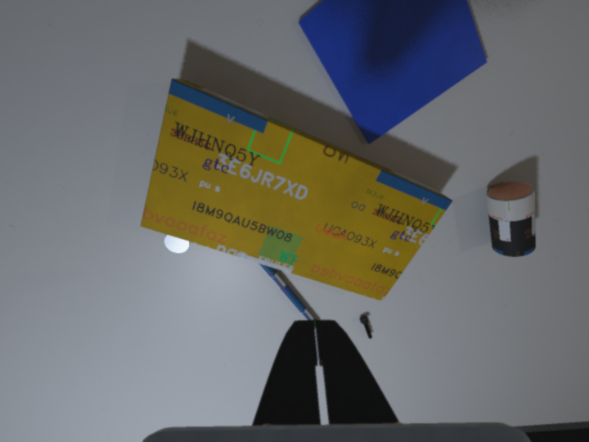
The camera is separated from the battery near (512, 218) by 9.2 in.
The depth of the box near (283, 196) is 8.4 in.
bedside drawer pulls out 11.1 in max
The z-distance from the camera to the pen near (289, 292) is 11.1 in.
